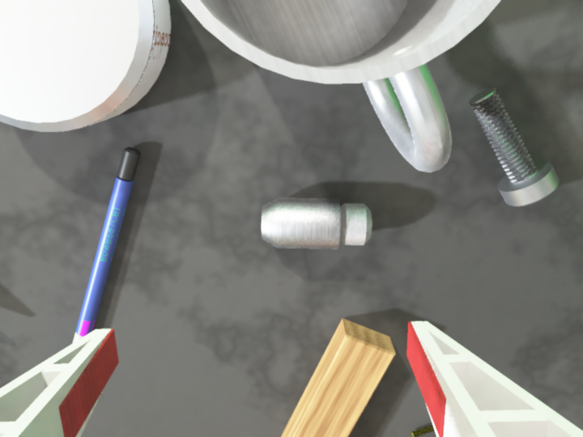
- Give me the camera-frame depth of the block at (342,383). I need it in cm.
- Approx. 23.9 cm
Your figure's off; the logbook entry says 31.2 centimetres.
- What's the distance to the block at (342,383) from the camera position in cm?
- 31.2 cm
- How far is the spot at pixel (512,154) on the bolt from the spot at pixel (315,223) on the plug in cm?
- Approx. 11.3 cm
